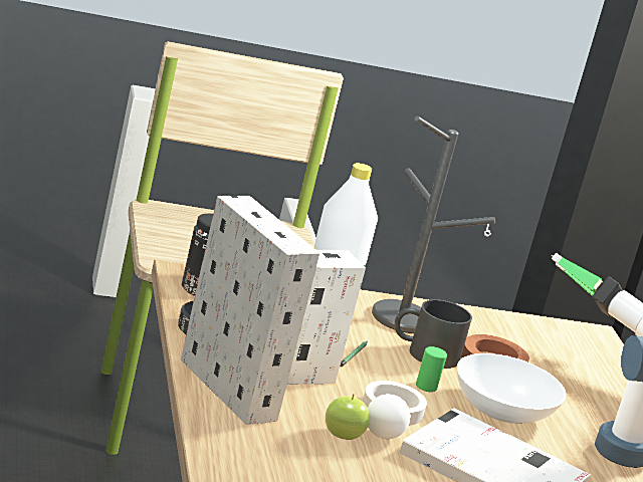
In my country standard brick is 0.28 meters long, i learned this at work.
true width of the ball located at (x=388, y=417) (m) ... 0.06
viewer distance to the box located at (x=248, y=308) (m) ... 2.52
